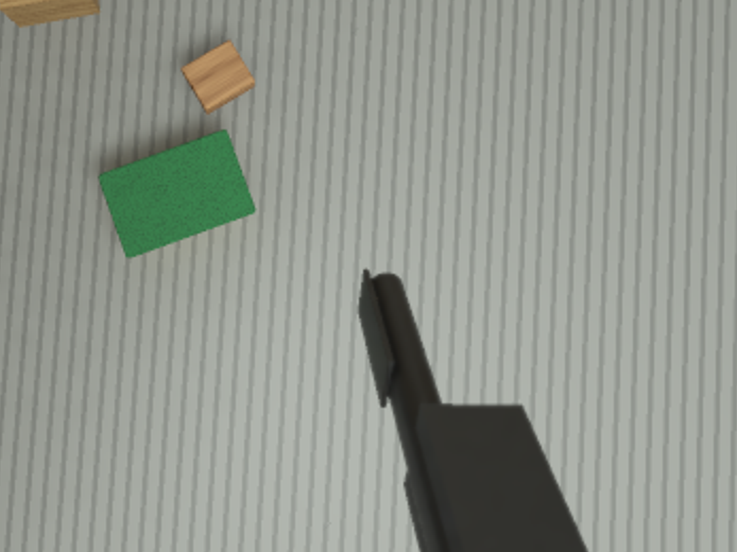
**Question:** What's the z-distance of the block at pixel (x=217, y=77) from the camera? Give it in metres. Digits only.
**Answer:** 0.449

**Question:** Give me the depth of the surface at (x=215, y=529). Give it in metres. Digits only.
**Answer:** 0.496

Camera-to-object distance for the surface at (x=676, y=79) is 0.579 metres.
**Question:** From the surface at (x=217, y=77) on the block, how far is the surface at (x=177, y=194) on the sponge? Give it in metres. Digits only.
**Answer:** 0.085

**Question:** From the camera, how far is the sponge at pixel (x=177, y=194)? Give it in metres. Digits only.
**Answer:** 0.49

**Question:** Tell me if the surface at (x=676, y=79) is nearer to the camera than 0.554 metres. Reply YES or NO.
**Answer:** NO

